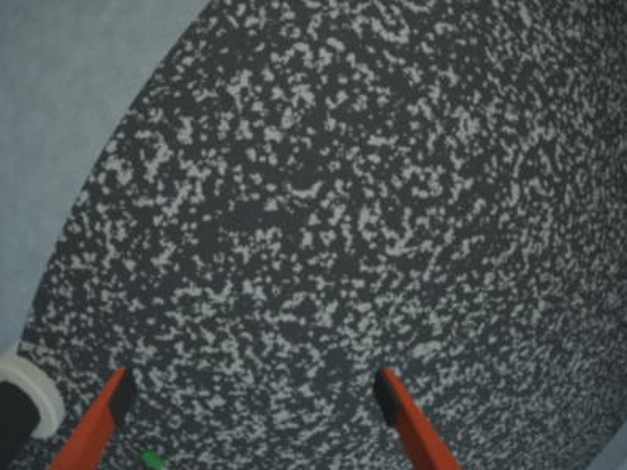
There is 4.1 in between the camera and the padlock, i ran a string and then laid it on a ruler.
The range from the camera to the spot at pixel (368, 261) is 9 in.
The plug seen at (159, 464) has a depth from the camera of 9 in.
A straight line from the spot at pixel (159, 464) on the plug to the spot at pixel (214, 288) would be 7.3 in long.
